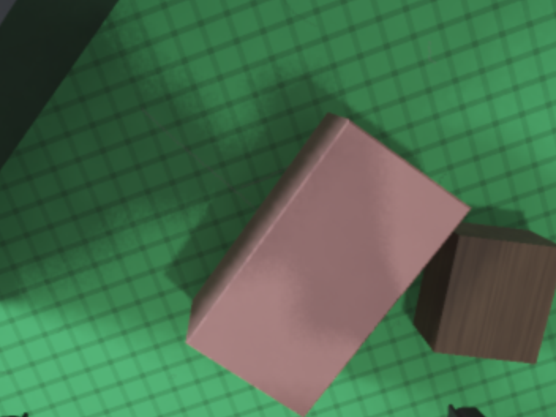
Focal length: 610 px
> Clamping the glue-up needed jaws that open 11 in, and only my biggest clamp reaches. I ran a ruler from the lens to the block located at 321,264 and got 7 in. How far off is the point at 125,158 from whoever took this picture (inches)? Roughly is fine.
The camera is 8 in from the point at 125,158.
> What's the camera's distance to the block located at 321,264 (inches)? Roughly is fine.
That's 7 in.
